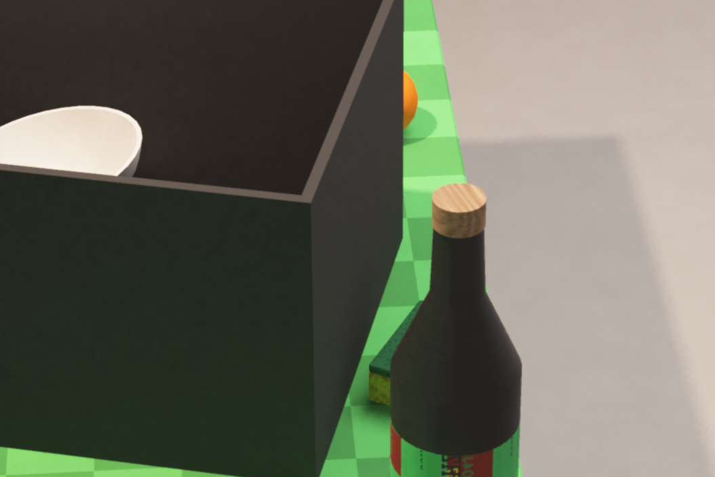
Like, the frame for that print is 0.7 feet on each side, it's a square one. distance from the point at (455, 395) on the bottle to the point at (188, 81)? About 1.7 feet
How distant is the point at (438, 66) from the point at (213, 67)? About 1 foot
